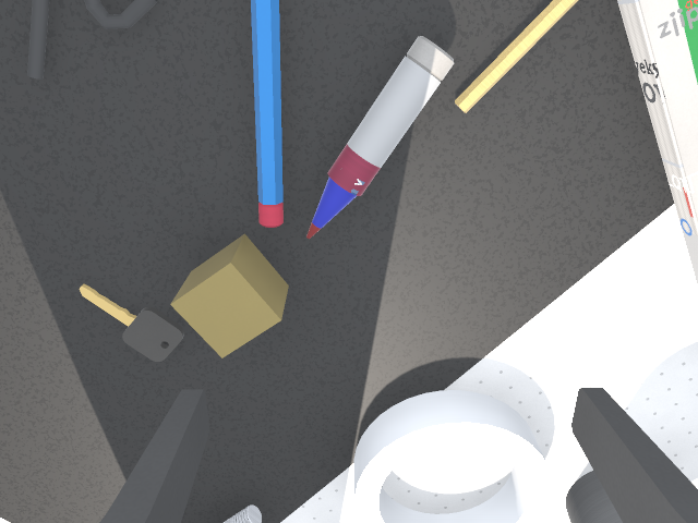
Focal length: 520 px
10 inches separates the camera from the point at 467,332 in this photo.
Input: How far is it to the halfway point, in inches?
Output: 5 inches.
